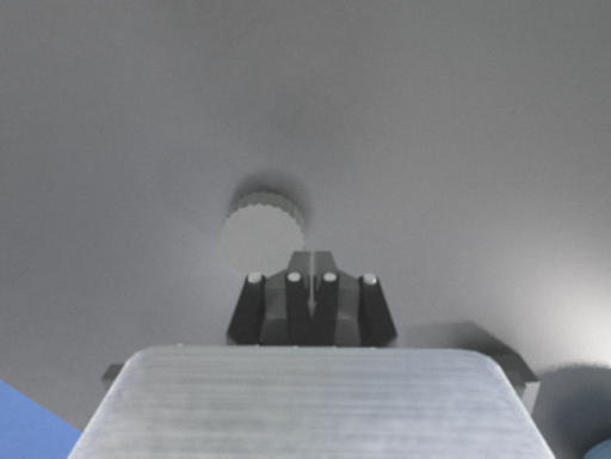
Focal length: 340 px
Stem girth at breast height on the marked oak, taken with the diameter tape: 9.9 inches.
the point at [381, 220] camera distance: 9.5 inches
